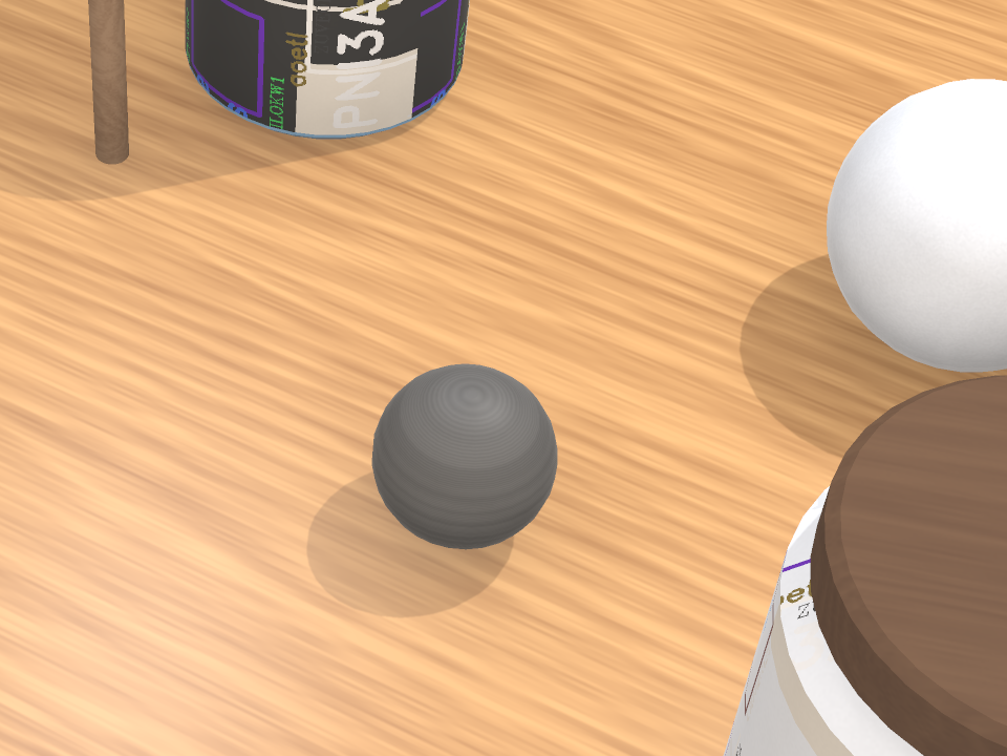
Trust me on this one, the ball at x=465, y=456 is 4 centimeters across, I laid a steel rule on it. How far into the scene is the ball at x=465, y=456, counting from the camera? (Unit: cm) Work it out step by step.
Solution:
Real size = 4.0 cm (your figure)
Edges: (372, 448), (556, 464)
Apparent size = √((556 − 372)² + (464 − 448)²) = 185 px
Focal length ≈ 2270 px
Depth = focal length × real size / apparent size = 2270 × 4.0 / 185 = 49.1 cm
